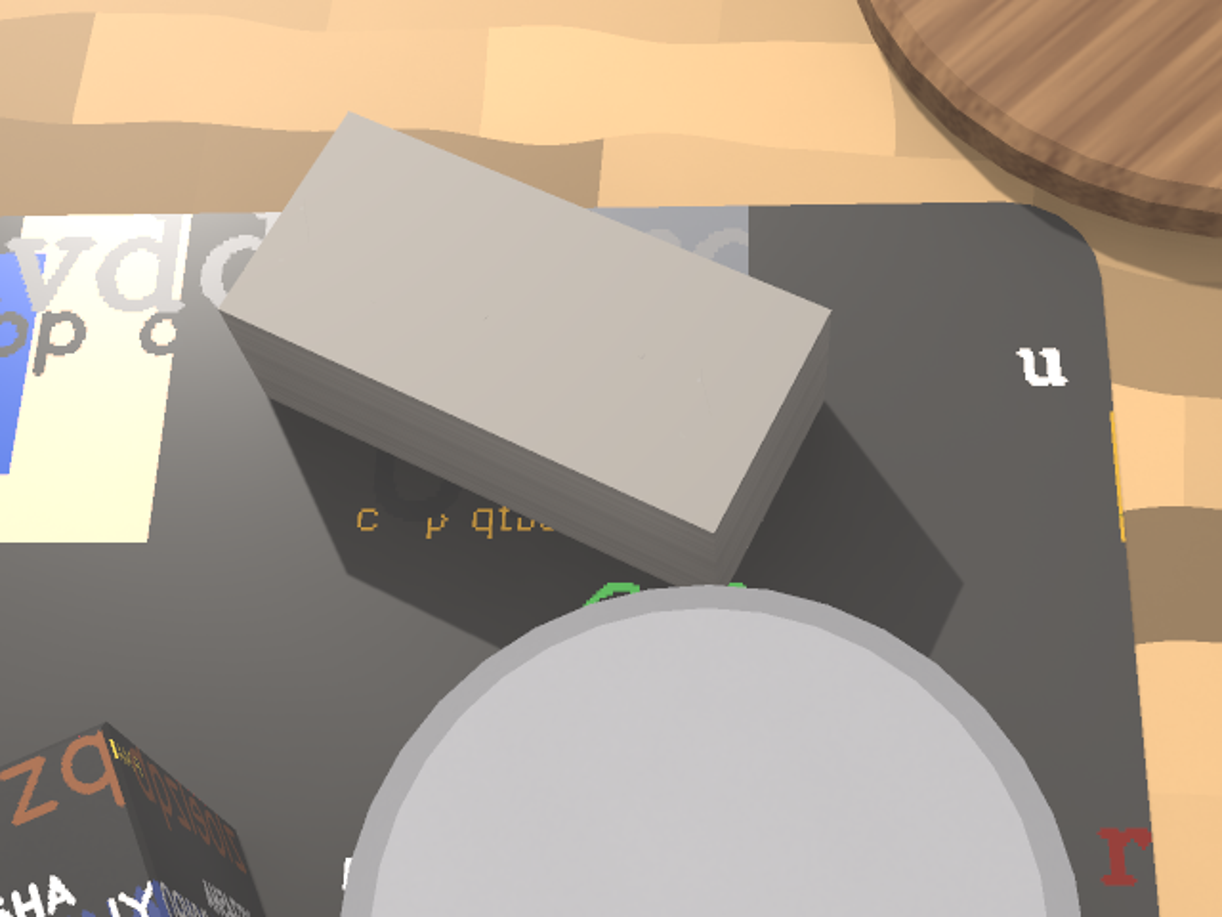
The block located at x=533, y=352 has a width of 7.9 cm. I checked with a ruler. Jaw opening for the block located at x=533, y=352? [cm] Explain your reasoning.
Actual size ~ 7.9 cm (as stated)
There's nothing to calculate: the width is 7.9 cm.
